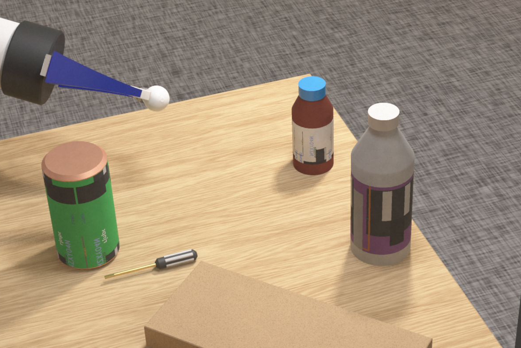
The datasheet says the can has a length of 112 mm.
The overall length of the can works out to 112 mm.
